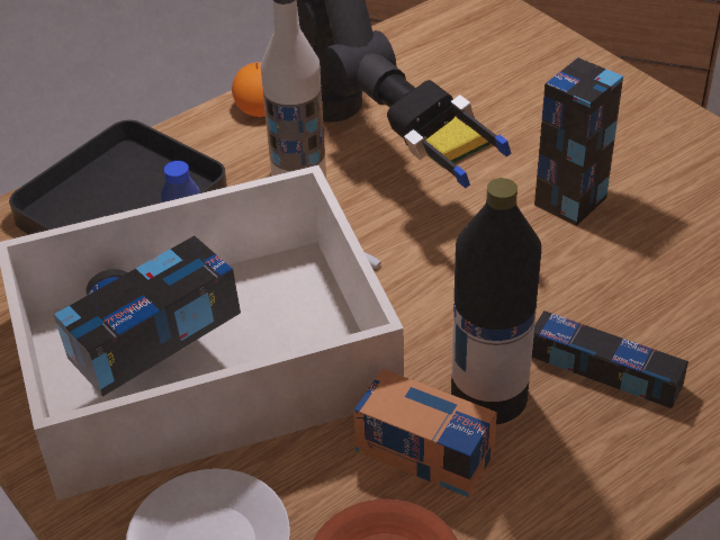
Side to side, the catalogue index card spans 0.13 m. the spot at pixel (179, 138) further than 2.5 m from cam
No
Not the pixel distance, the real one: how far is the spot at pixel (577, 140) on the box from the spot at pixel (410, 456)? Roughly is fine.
0.5 m
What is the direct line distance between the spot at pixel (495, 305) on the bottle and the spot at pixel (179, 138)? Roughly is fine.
0.7 m
